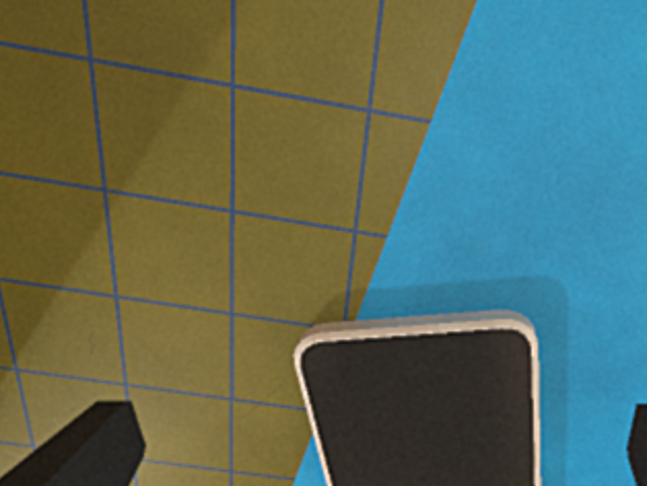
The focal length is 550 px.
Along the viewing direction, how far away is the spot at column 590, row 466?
172 mm
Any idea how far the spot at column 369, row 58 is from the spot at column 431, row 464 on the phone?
126 mm
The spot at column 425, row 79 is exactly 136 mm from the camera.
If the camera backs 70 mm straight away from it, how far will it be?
206 mm
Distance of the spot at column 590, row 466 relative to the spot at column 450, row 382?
69 mm
